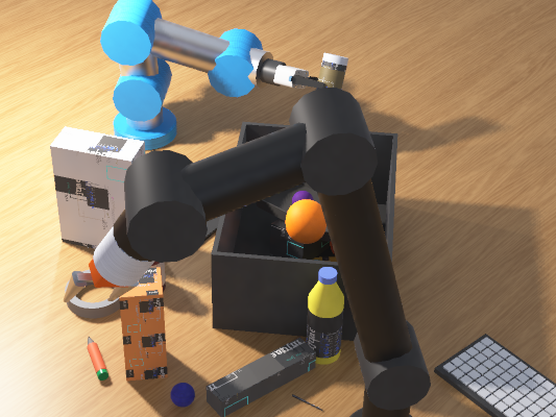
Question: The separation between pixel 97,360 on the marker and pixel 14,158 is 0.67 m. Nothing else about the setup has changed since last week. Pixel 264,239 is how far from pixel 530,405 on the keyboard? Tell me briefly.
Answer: It comes to 0.63 m.

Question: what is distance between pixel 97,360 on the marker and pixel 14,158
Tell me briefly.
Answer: 0.67 m

